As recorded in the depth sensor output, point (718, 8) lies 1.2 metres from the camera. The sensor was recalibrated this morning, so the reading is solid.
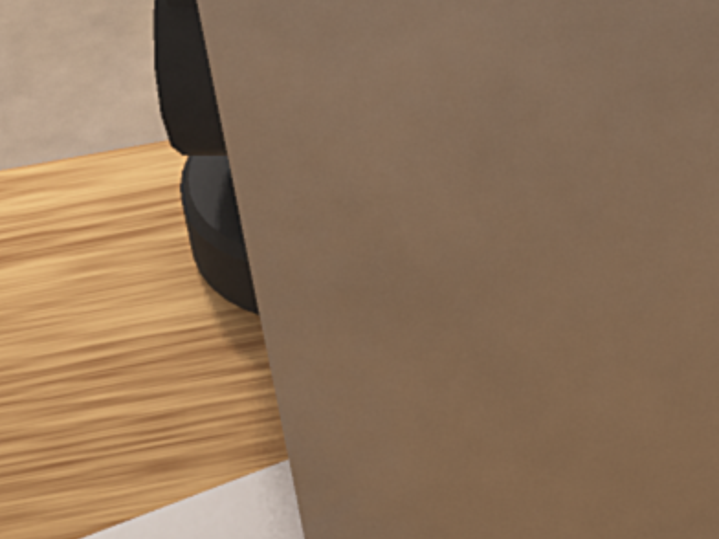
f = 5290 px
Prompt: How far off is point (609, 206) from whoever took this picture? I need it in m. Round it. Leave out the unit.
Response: 1.2

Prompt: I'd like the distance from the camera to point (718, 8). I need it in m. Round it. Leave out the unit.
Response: 1.2

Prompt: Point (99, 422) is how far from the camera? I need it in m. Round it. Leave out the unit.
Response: 1.6

